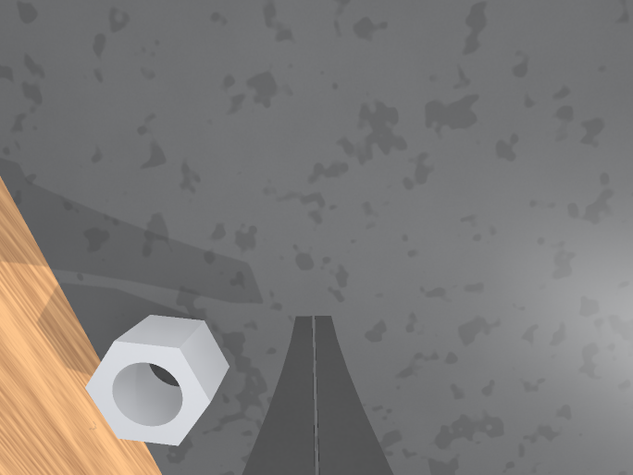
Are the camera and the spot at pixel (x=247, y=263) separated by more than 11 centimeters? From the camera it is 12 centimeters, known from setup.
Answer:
Yes.
